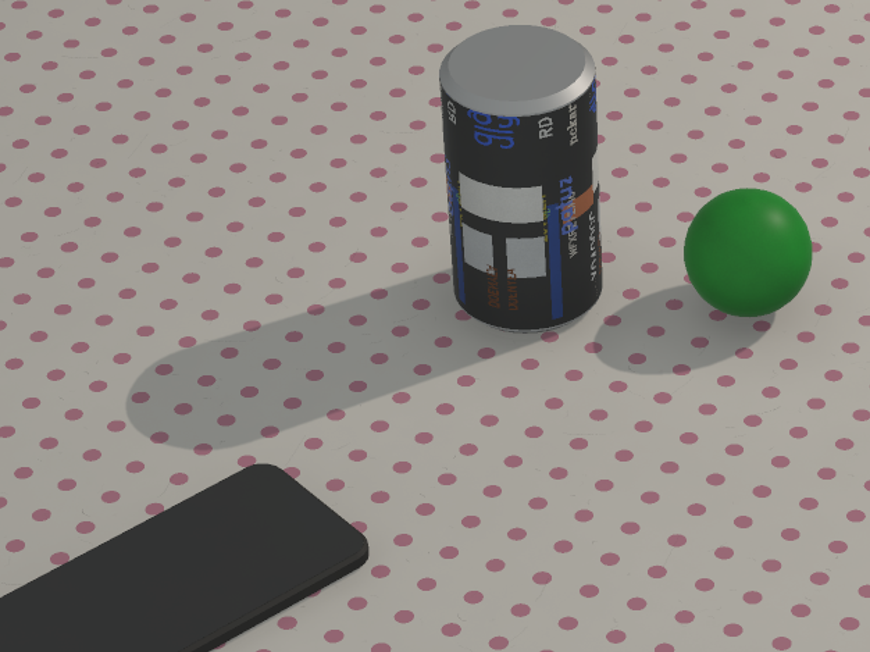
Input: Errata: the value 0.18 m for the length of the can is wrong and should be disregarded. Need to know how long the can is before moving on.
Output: 0.13 m.
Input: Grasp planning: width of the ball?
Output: 0.06 m.
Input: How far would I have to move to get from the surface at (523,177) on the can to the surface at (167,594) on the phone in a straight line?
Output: 0.24 m.
